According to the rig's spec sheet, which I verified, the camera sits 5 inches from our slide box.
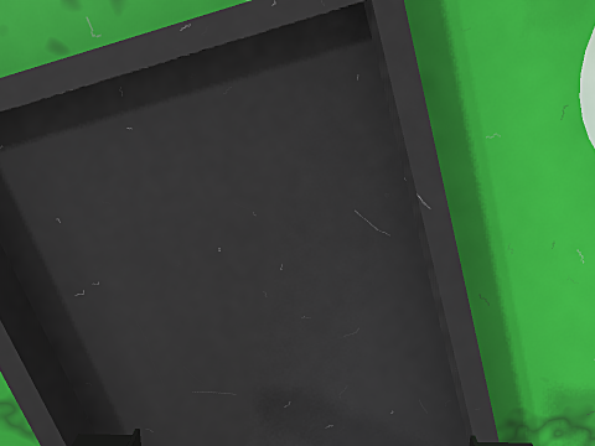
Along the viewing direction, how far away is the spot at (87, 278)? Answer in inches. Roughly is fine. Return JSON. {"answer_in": 6}
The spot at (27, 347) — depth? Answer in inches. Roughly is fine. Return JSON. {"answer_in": 5}
